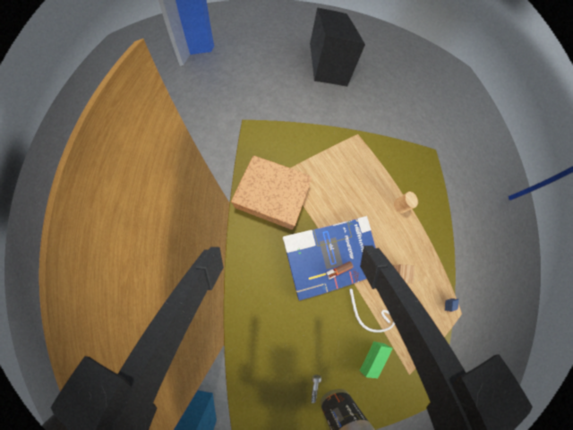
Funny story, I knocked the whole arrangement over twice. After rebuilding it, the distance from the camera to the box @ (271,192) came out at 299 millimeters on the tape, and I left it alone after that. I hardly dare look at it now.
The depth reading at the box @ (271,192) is 299 millimeters.
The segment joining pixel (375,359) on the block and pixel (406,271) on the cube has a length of 159 millimeters.
